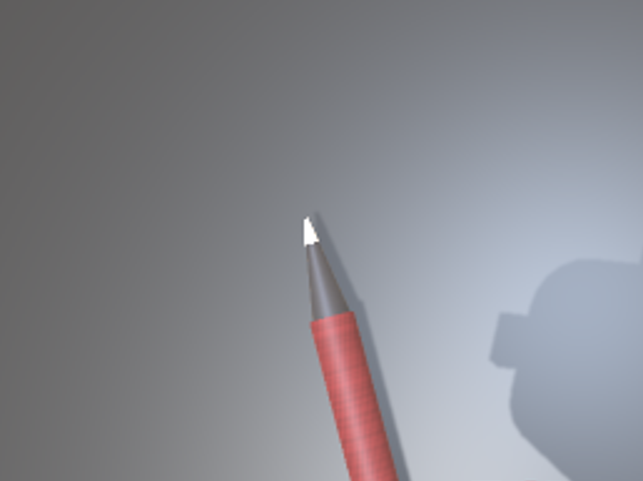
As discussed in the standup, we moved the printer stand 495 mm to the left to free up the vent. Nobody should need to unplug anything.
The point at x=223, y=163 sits 231 mm from the camera.
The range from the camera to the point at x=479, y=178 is 213 mm.
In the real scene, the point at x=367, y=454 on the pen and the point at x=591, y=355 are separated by 51 mm, point to point.
